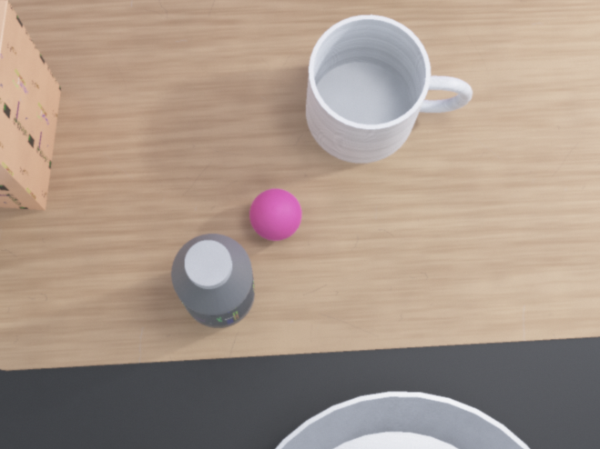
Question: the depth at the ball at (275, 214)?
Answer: 72.7 centimetres

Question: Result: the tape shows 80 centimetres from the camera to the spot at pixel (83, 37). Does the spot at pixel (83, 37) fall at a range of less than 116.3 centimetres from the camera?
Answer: yes

